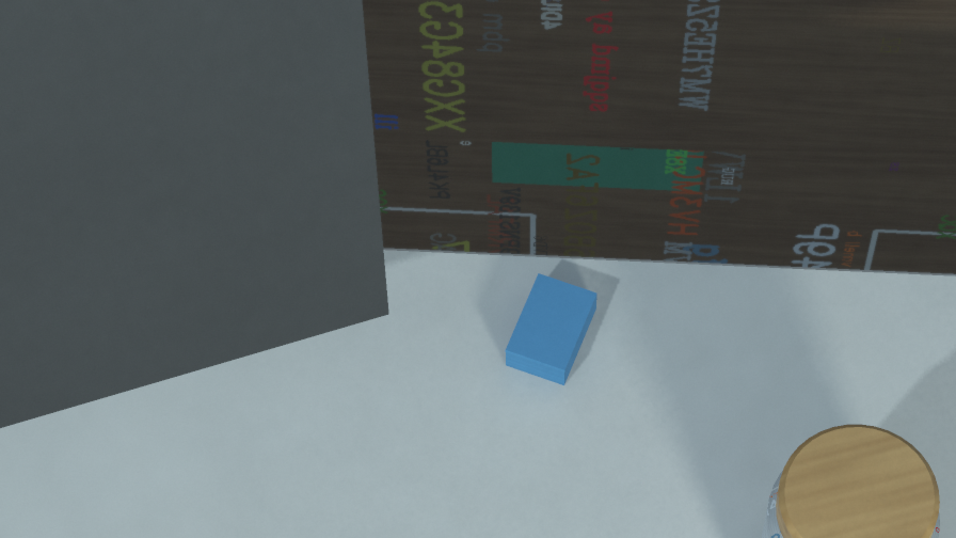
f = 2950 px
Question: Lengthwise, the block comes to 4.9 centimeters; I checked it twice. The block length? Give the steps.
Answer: Real span = 4.9 cm (given)
Answer: 4.9 cm
